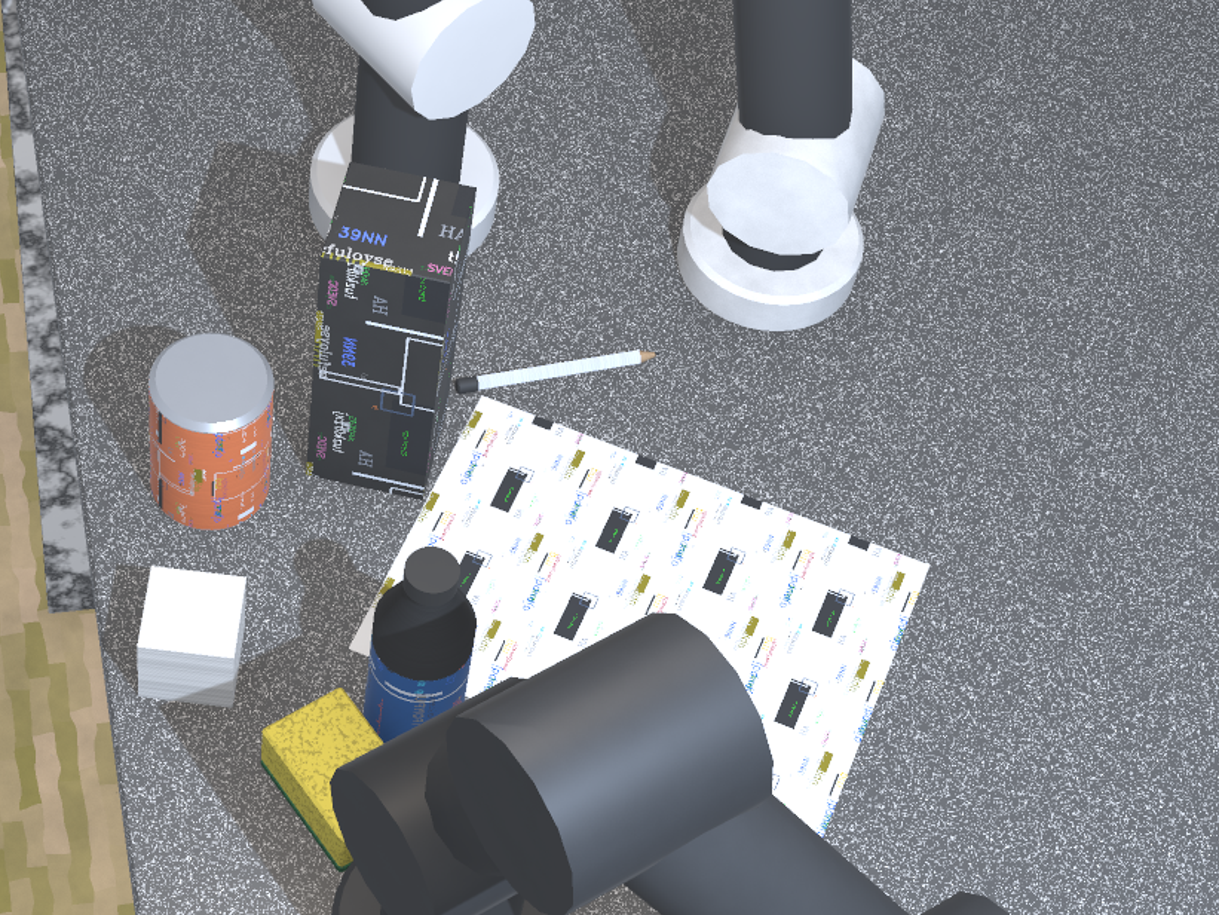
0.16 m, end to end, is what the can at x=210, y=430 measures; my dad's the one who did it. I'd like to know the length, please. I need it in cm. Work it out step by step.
Actual size ≈ 16.0 cm (as stated)
Answer: 16.0 cm
